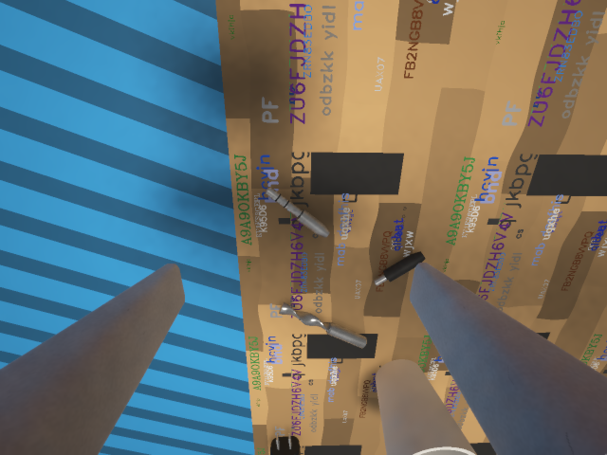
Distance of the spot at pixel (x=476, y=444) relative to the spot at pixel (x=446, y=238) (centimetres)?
27.1 centimeters.

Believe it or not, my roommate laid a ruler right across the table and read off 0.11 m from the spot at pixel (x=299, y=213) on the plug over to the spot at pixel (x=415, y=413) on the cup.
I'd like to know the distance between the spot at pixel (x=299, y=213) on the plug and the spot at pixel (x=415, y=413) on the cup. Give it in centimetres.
11 centimeters.

